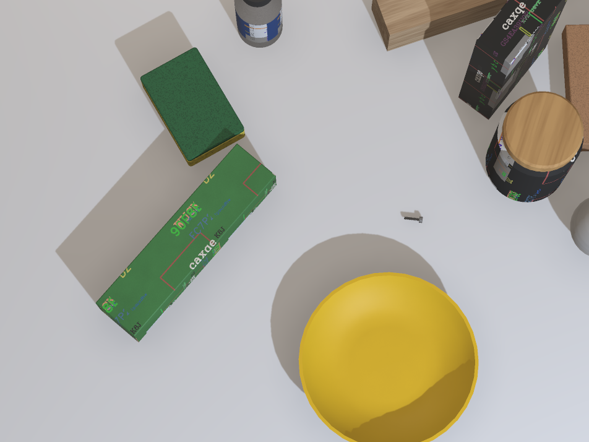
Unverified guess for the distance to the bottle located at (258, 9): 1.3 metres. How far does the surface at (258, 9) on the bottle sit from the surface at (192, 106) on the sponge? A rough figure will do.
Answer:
Looks like 0.1 metres.
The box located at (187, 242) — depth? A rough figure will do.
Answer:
The camera is 1.4 metres from the box located at (187, 242).
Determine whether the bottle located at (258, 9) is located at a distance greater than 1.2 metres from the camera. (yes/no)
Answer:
yes
